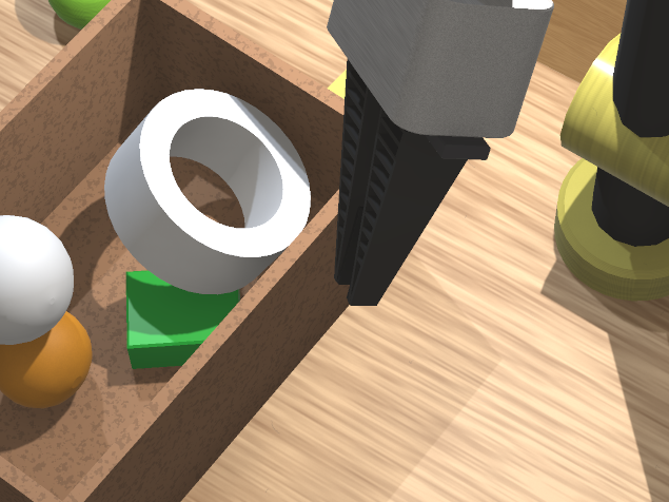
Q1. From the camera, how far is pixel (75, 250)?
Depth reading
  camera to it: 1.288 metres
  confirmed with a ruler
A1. 1.288 metres

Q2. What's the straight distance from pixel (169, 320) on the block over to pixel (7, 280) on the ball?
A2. 0.128 metres

